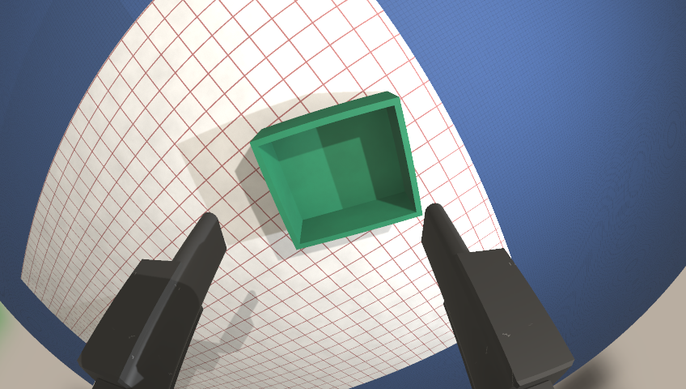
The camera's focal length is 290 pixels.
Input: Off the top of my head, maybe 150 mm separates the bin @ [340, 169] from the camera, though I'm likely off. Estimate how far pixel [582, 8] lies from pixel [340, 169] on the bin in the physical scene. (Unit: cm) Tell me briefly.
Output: Approximately 136.9 centimetres.
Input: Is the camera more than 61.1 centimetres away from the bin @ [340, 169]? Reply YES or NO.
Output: NO
